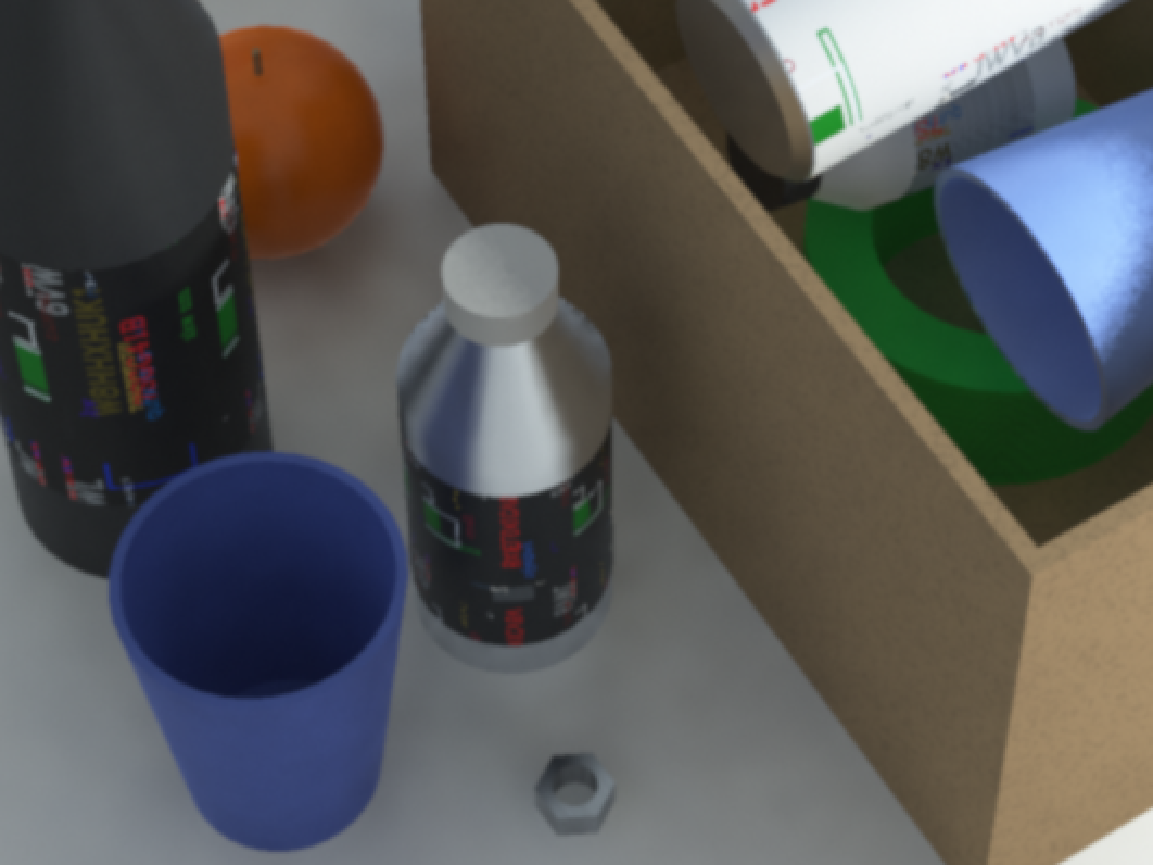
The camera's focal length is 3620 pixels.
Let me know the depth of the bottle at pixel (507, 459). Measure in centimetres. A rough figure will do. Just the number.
95
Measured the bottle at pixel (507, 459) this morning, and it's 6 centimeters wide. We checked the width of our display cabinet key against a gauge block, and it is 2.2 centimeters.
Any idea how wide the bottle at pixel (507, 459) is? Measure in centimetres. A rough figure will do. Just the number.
6
